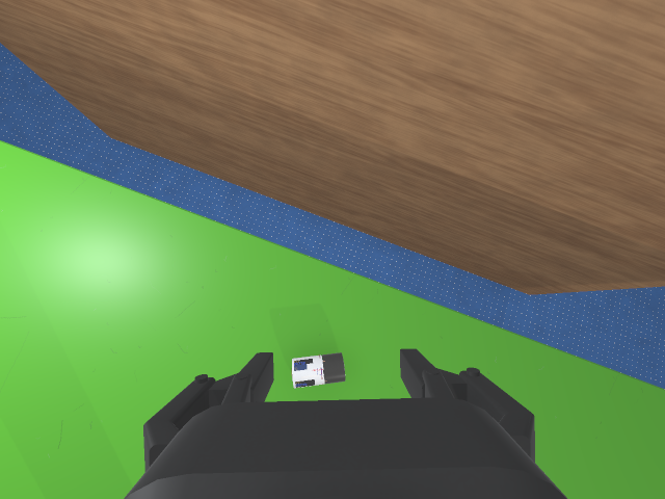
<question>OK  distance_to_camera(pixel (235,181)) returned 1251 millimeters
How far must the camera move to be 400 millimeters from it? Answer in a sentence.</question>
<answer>Going by the figure you gave, it's 851 millimeters.</answer>
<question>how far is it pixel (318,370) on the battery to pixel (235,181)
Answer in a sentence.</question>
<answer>I get 1069 millimeters.</answer>
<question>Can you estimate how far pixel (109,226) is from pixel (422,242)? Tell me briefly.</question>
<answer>Straight line: 994 millimeters.</answer>
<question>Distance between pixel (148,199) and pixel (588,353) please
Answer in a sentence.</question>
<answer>It comes to 1685 millimeters.</answer>
